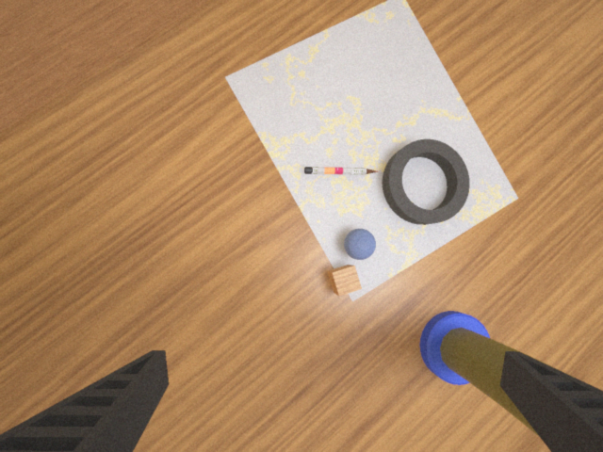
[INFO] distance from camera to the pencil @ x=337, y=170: 41.4 centimetres
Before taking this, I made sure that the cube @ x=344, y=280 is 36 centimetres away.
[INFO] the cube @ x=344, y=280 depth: 36 centimetres
